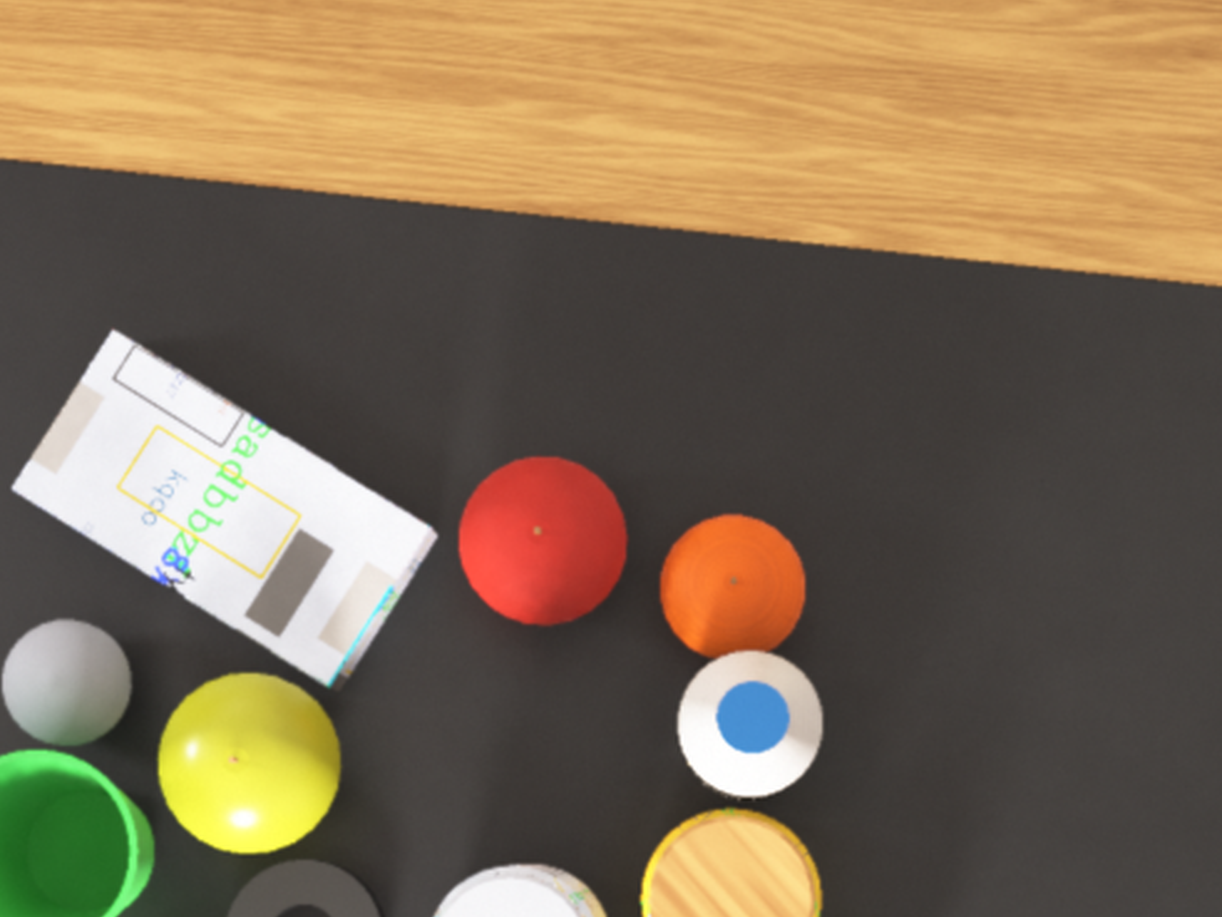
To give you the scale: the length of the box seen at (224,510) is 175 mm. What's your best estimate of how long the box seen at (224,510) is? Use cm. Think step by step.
Actual span = 17.5 cm (your figure)
There's nothing to calculate: the length is 17.5 cm.
